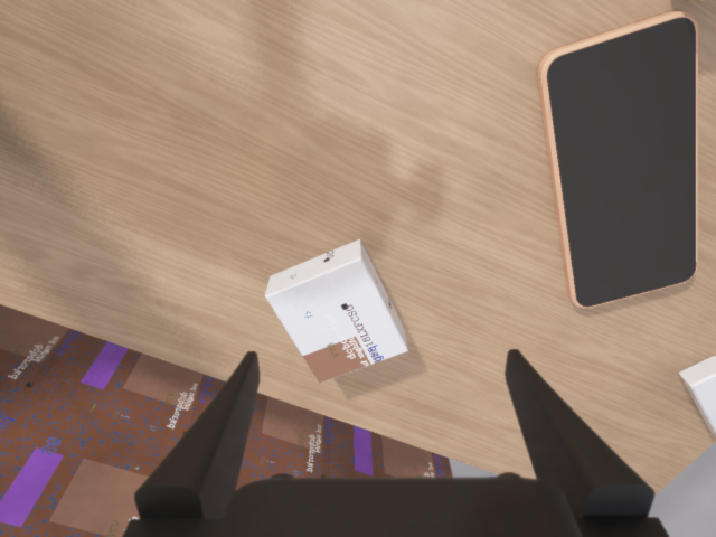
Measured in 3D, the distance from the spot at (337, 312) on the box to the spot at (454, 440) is 5.6 inches.
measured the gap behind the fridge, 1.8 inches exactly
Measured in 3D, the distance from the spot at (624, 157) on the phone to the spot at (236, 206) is 7.6 inches.
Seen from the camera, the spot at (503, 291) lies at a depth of 11.7 inches.
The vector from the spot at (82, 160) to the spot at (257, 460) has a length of 15.3 inches.
